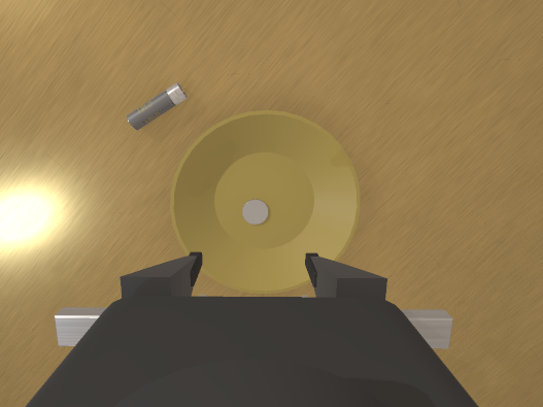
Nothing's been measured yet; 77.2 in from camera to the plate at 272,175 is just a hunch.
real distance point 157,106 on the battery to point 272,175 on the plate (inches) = 4.4
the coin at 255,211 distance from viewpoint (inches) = 10.9
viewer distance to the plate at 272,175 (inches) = 10.7
